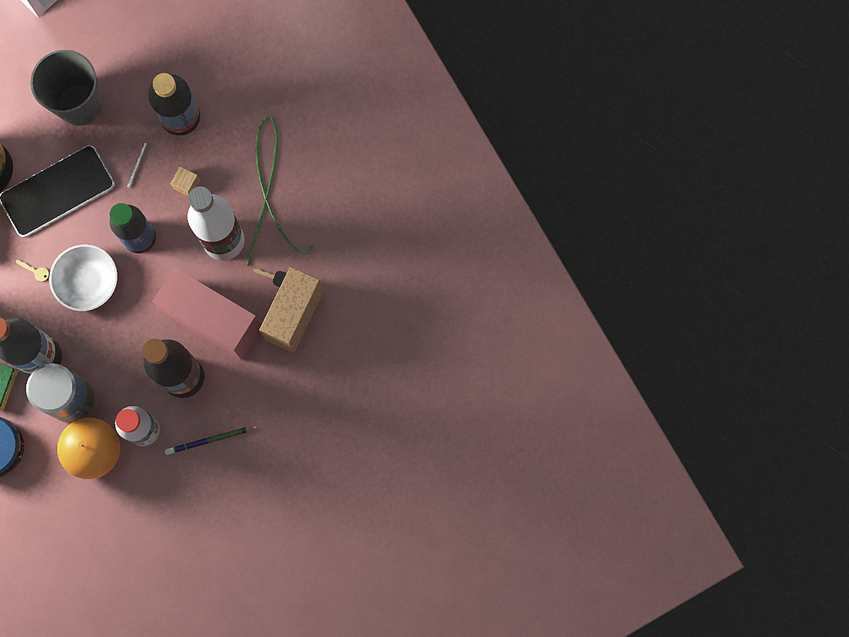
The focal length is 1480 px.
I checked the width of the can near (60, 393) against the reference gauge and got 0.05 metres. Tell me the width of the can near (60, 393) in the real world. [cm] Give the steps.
Physical size ≈ 5.0 cm (your figure)
No estimate is needed, so the answer is 5.0 cm.
